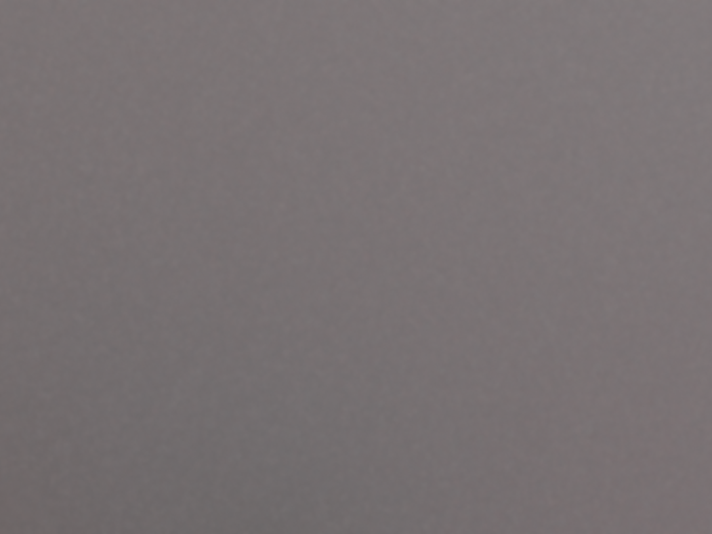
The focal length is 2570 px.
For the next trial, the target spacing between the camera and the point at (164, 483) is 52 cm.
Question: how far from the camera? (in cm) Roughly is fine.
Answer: About 56 cm

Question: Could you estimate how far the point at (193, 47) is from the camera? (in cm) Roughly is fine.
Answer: About 49 cm

